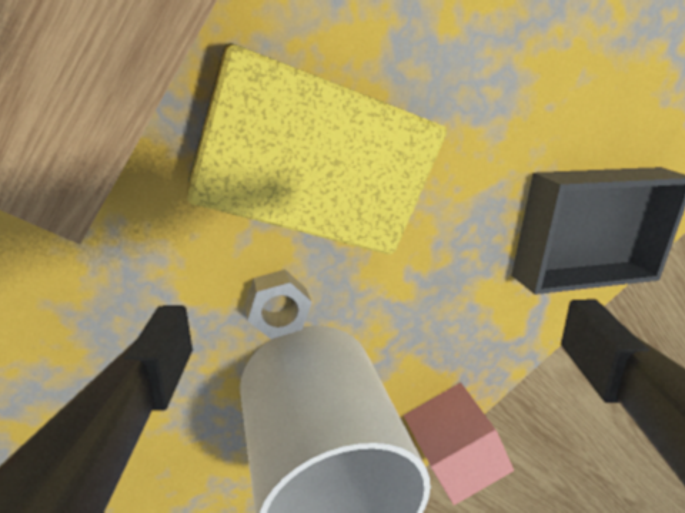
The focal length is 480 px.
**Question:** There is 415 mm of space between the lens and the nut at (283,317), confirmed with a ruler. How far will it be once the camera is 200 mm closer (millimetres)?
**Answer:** 215 mm

